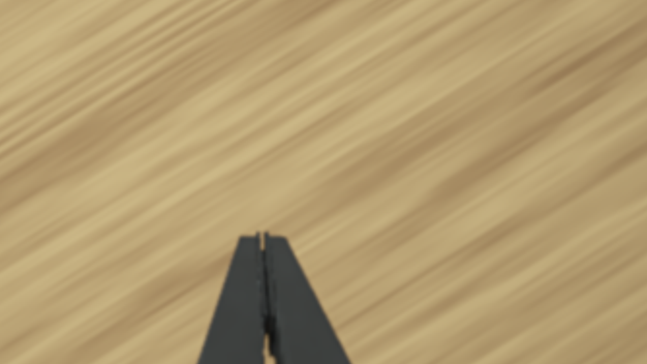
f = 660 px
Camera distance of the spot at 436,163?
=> 23.2 cm
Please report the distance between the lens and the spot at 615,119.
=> 23.9 cm
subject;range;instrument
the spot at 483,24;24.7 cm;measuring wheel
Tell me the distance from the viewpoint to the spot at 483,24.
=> 24.7 cm
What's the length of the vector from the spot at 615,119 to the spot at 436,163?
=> 6.1 cm
